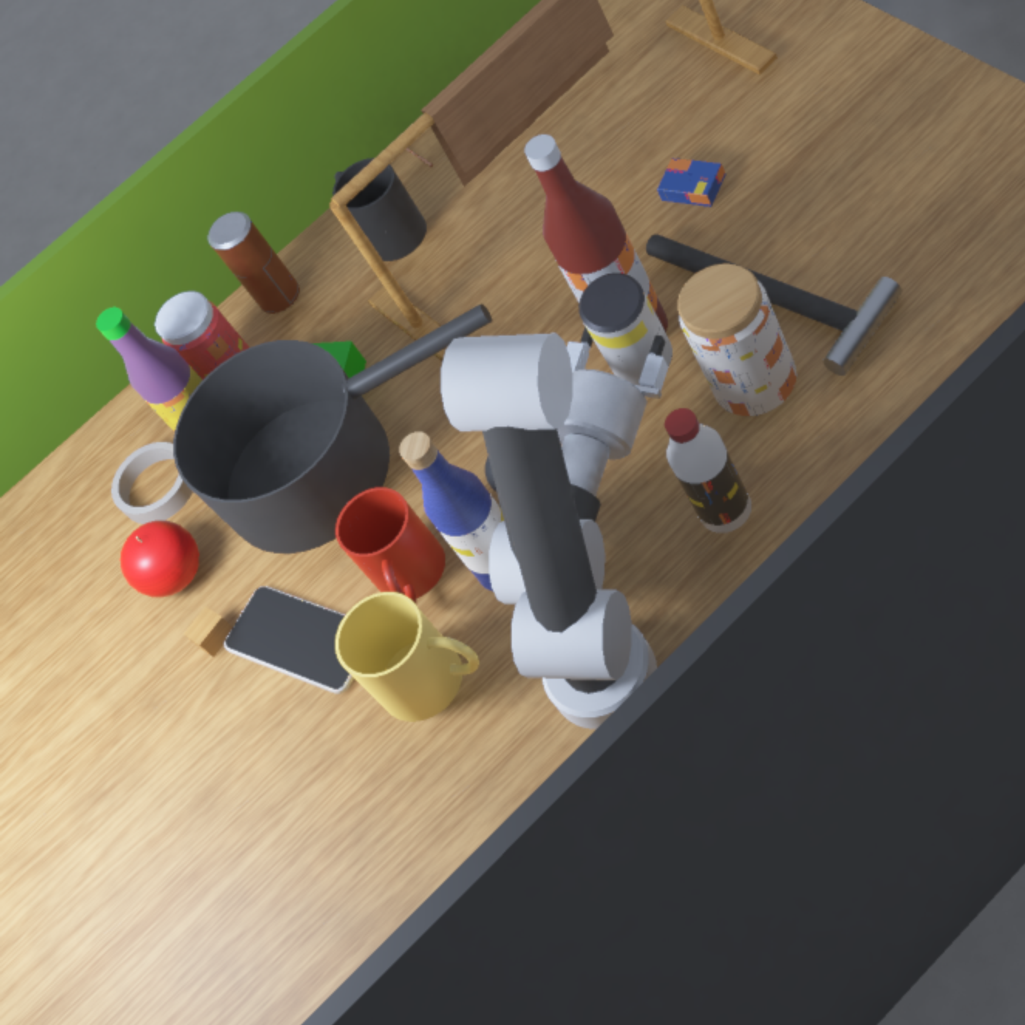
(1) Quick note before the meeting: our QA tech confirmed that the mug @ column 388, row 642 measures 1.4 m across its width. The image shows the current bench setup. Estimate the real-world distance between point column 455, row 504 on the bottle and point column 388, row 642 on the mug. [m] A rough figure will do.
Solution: 0.2 m
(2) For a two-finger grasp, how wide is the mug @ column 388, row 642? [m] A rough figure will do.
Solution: It looks closer to 0.1 m, so I'd double-check that 1.4 m.
